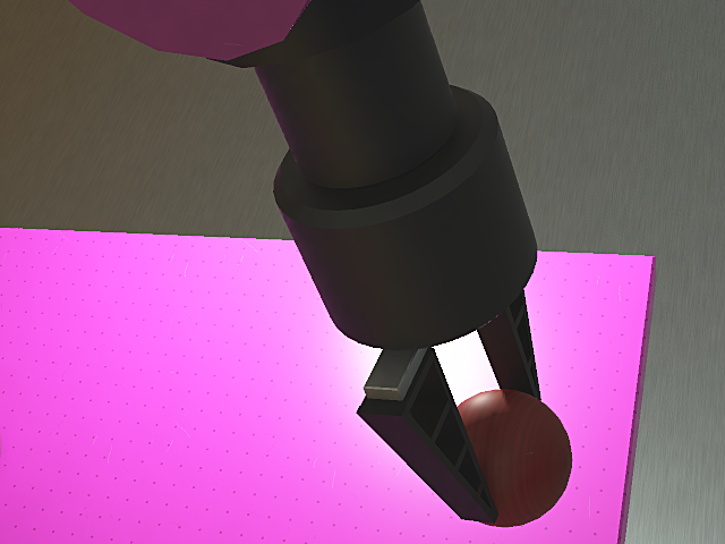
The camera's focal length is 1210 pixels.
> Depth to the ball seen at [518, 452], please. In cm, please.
47.5 centimetres
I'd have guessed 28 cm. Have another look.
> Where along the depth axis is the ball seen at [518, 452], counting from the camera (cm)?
47.5 centimetres
